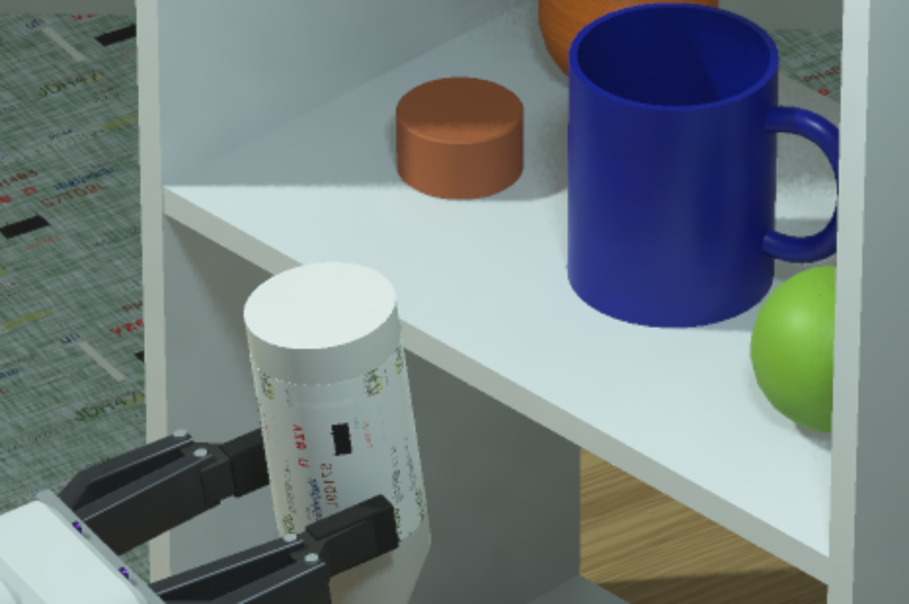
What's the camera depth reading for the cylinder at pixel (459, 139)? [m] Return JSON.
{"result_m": 3.08}

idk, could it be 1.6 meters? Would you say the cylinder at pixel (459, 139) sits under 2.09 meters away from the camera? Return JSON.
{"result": false}

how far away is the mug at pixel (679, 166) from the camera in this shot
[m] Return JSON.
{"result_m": 2.98}

